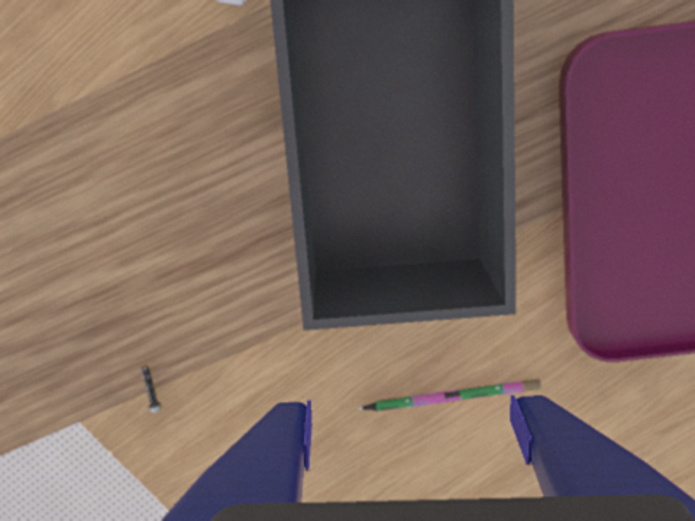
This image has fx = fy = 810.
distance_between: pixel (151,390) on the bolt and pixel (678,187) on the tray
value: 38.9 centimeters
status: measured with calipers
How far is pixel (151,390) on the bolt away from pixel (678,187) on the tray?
38.9 centimeters
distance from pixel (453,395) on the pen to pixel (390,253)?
11.7 centimeters
